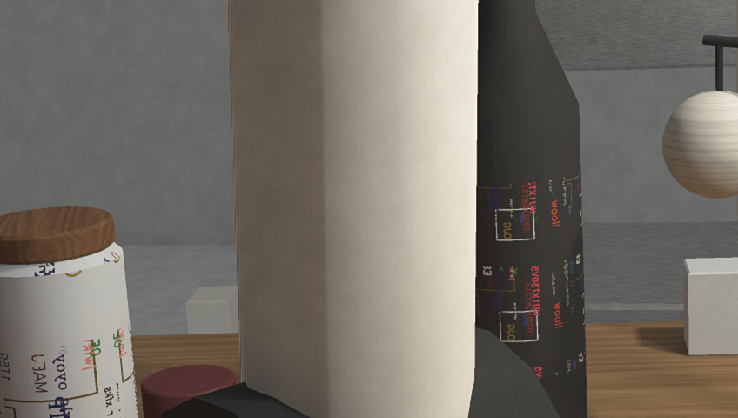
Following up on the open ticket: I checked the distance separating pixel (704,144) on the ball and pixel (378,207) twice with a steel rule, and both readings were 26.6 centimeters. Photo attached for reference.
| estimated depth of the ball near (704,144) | 57 centimeters |
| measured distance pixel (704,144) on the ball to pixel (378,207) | 26.6 centimeters |
